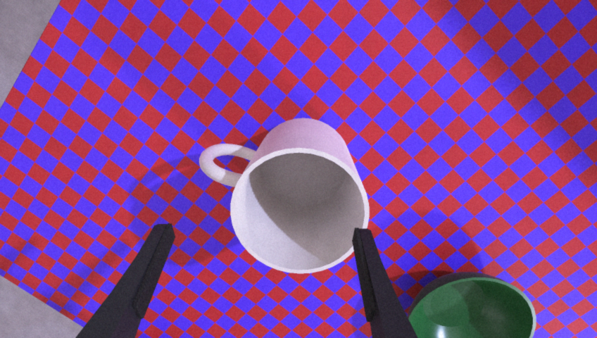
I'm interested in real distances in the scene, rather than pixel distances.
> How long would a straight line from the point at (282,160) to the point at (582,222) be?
About 12.1 inches apart.
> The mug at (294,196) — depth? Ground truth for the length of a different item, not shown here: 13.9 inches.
12.5 inches.
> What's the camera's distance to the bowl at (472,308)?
It's about 13.9 inches away.
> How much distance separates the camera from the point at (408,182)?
Around 12.3 inches.
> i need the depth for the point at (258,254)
About 8.7 inches from the camera.
